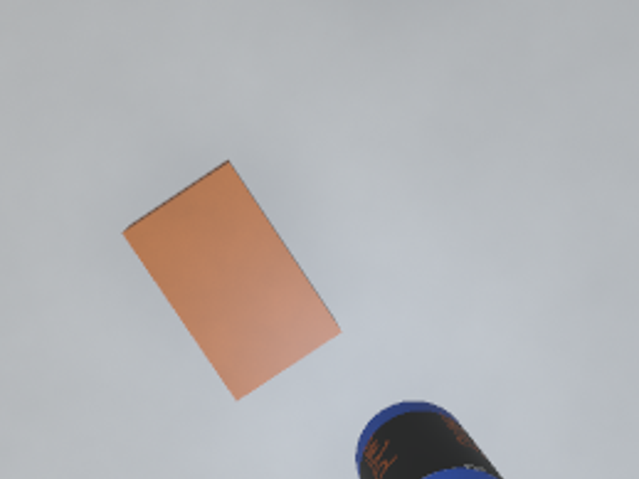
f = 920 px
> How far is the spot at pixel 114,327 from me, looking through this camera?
0.423 meters
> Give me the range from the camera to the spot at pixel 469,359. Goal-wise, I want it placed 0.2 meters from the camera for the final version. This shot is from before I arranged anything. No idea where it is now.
0.444 meters
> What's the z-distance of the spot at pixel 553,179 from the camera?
0.437 meters
